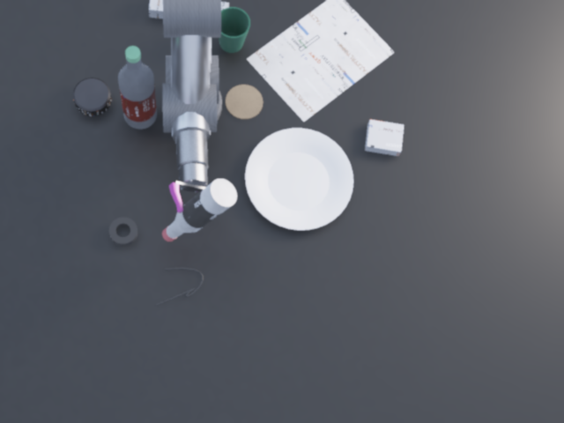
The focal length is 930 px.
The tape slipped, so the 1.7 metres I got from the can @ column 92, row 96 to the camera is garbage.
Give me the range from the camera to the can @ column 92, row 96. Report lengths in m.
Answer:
2.14 metres.
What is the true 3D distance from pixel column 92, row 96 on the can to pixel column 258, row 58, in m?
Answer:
0.41 metres.
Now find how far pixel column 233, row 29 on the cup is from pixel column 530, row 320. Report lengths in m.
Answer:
0.97 metres.
